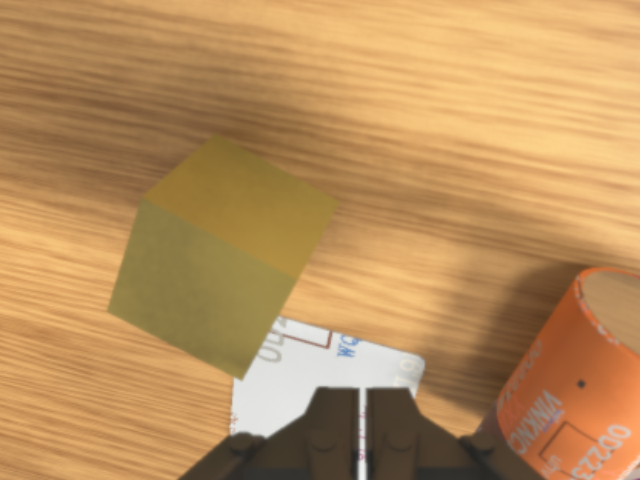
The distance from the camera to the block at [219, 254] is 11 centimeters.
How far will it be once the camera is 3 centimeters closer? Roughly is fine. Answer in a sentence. Going by the figure you gave, it's 8 centimeters.
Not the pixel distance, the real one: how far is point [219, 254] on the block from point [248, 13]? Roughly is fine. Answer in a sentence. It comes to 5 centimeters.
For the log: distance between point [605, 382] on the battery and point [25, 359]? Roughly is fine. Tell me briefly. Straight line: 17 centimeters.
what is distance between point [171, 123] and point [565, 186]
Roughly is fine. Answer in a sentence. I get 9 centimeters.
